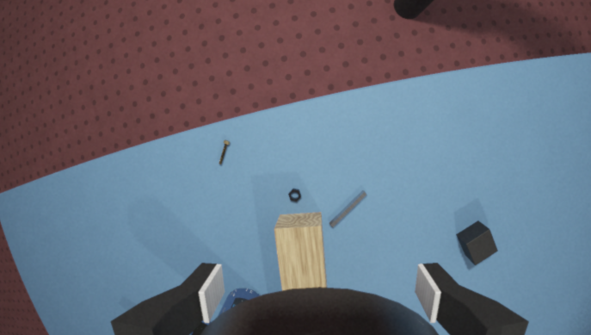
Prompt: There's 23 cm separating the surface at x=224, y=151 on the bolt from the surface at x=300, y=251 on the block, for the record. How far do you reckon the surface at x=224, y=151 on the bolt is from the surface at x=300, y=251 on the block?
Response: 23 cm

